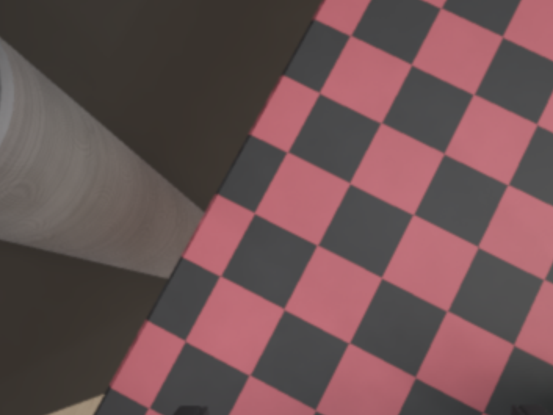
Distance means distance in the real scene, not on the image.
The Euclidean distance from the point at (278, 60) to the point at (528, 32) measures 39.7 cm.
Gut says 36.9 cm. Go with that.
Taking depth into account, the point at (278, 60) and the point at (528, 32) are 39.7 cm apart.
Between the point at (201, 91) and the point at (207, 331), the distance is 29.2 cm.
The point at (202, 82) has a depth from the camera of 41.8 cm.
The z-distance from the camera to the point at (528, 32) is 19.5 cm.
